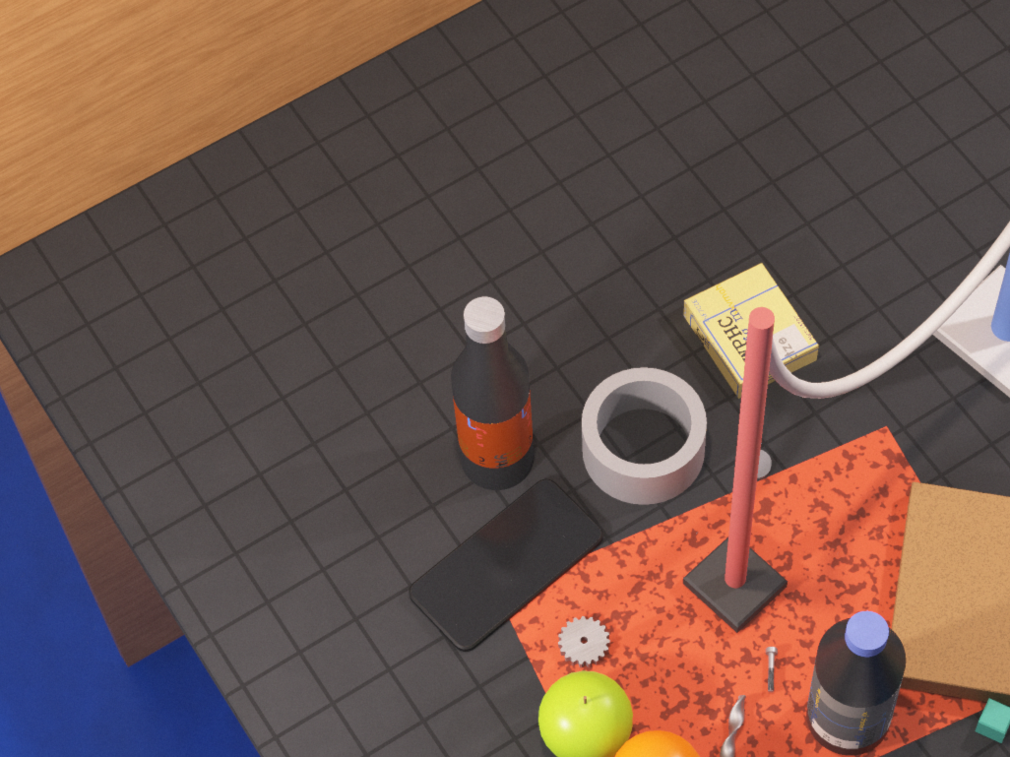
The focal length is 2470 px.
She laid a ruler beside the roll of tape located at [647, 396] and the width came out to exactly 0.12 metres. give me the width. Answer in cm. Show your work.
Physical size ~ 12.0 cm (your figure)
No estimate is needed, so the answer is 12.0 cm.
